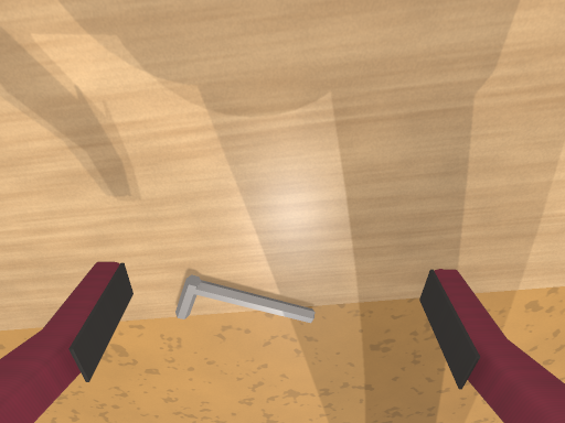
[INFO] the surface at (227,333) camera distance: 6.6 in
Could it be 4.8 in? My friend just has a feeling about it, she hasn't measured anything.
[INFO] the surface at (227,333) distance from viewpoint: 6.6 in
